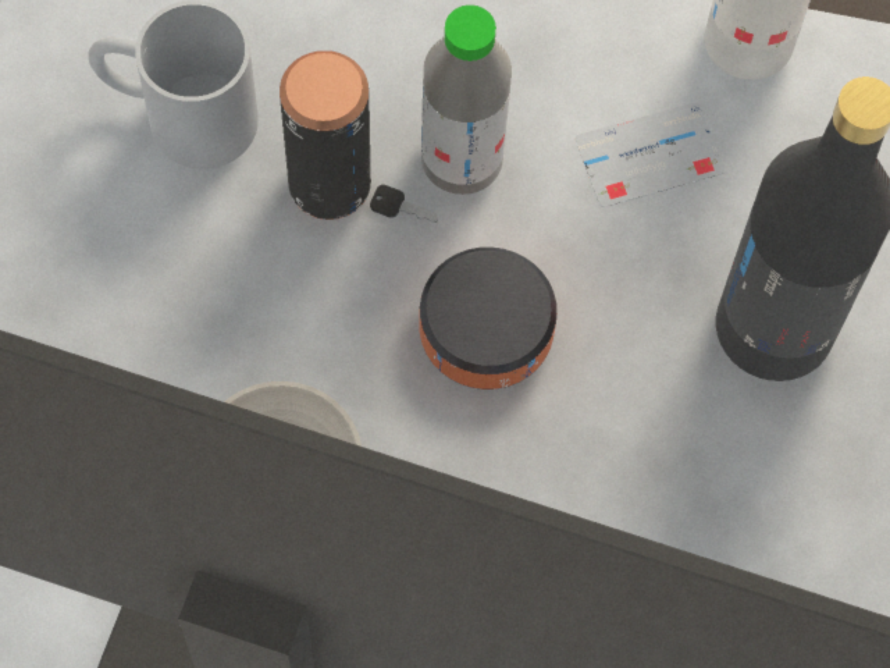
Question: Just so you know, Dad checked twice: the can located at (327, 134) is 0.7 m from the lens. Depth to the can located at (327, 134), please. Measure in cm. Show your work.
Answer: Depth: about 70.0 cm, as given
There's nothing to calculate: the depth is 70.0 cm.
